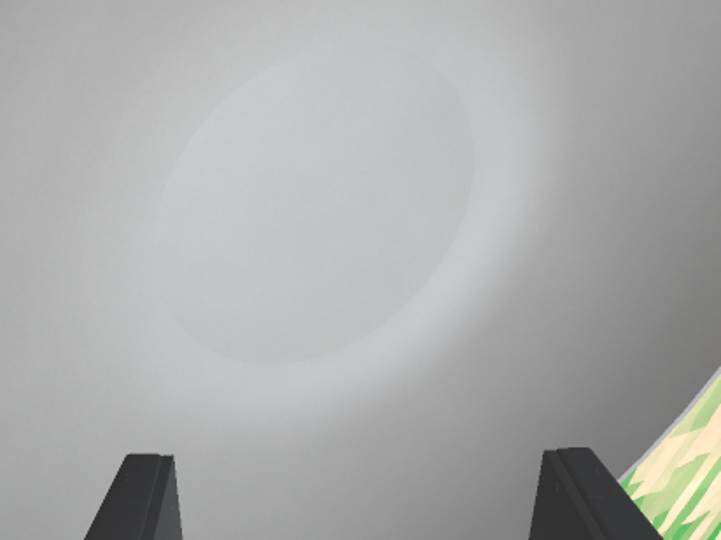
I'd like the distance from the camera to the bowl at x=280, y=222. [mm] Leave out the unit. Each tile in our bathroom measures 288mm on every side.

127

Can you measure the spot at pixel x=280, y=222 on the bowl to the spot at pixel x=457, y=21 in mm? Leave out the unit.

49

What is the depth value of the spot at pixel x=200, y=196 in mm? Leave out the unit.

115

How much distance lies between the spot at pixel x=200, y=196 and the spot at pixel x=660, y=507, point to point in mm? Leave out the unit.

335

